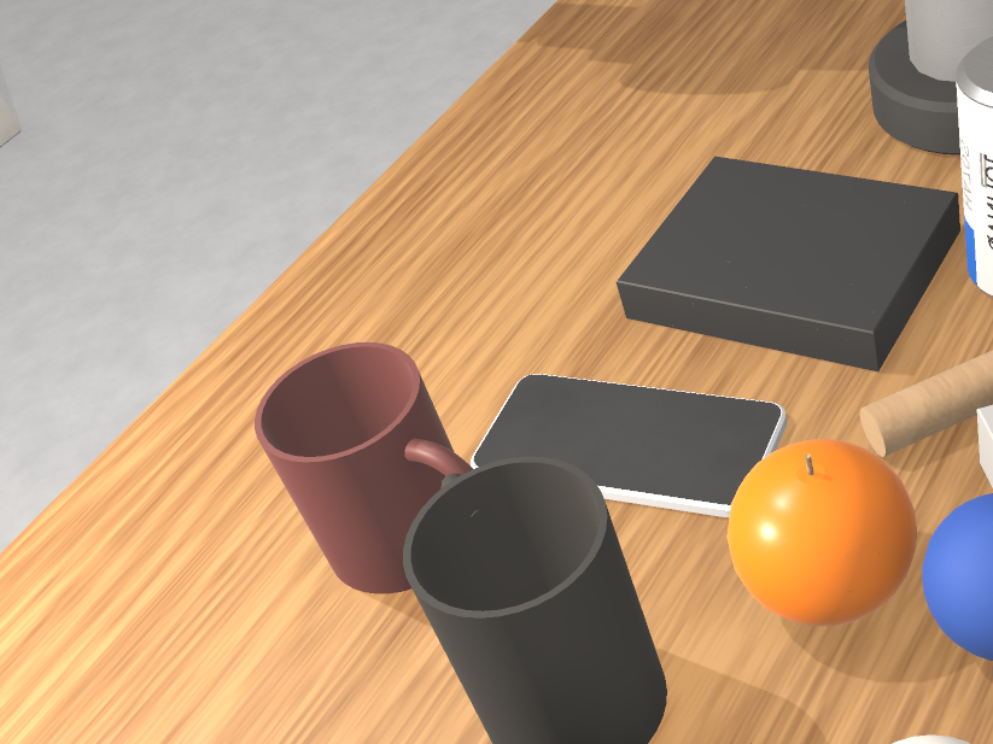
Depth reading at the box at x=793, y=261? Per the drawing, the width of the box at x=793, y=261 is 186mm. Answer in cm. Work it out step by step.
Physical size = 18.6 cm (given)
Edges: (659, 227), (928, 284)
Apparent size = sqrt((928 - 659)**2 + (284 - 227)**2) = 275 px
Focal length ~ 1410 px
Distance = focal length * physical size / apparent size = 1410 * 18.6 / 275 = 95.4 cm
